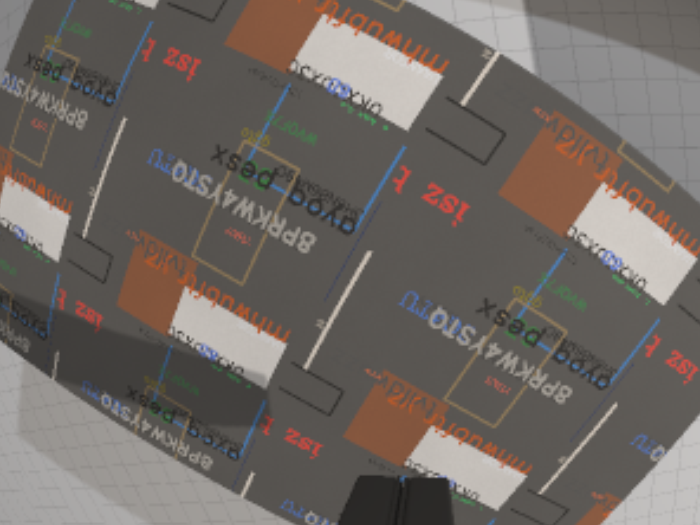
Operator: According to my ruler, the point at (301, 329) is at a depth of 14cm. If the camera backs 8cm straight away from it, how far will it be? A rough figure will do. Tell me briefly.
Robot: It works out to 22cm.
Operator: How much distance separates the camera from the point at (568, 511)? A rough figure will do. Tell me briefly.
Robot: The depth is 14cm.
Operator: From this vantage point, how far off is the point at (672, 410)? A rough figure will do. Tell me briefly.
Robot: 12cm.
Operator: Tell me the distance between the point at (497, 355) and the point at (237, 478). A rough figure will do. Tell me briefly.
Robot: I get 10cm.
